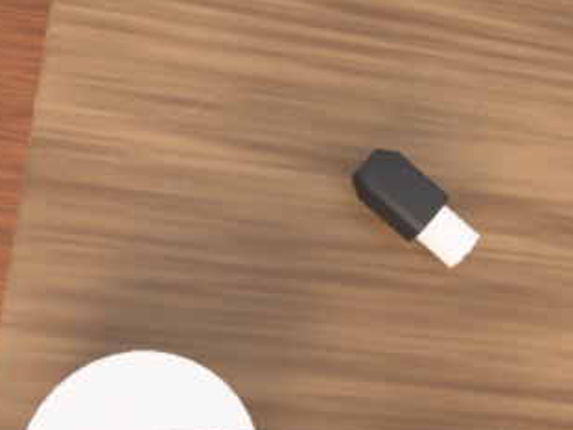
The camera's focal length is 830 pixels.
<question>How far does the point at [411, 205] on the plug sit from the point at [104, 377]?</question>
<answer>10.6 cm</answer>
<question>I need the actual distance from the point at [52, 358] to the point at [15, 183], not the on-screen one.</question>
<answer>87.8 cm</answer>
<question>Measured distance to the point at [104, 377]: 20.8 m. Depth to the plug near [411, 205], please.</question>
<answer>25.4 cm</answer>
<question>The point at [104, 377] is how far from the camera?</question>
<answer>20.8 m can't be right. It looks like about 20.8 cm.</answer>
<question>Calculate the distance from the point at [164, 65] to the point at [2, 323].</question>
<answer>9.5 cm</answer>
